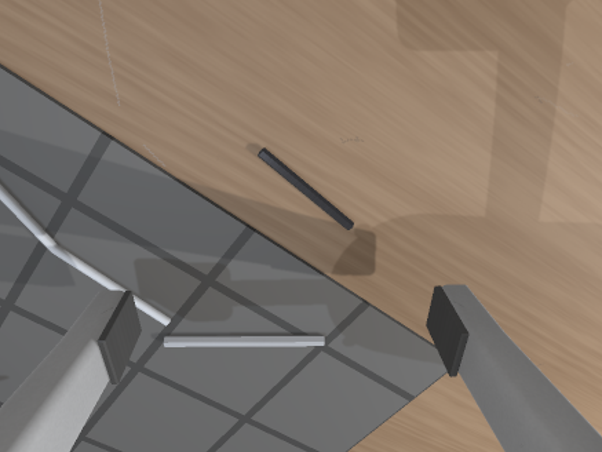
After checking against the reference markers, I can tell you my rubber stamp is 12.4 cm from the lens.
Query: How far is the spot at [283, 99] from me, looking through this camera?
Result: It's about 11.4 cm away.
